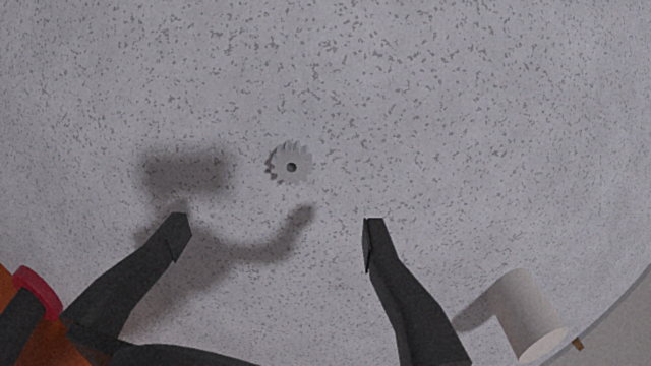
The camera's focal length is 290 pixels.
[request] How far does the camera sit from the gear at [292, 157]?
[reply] Looks like 16 centimeters.
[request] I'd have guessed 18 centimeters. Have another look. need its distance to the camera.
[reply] 16 centimeters or so.
